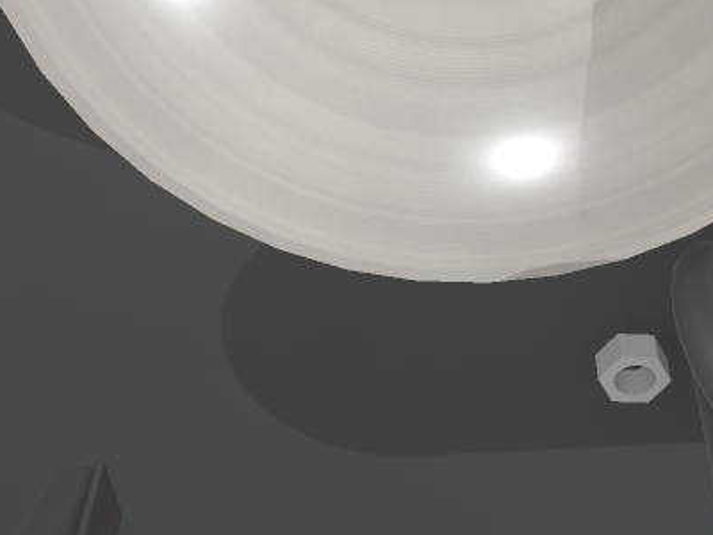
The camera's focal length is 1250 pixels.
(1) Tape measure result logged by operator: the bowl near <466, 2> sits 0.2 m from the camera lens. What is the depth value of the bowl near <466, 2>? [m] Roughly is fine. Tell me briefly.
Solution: The z-distance from the camera to the bowl near <466, 2> is 0.2 m.
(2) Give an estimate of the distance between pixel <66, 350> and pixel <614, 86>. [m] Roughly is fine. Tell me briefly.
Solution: From pixel <66, 350> to pixel <614, 86> it is 0.13 m.
